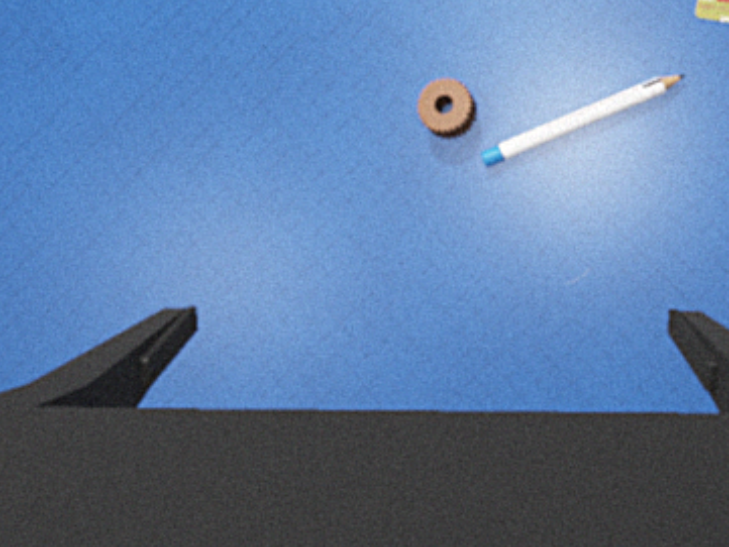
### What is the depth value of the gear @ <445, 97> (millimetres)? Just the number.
418

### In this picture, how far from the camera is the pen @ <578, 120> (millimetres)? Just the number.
398

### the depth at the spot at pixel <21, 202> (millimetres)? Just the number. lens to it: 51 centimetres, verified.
510

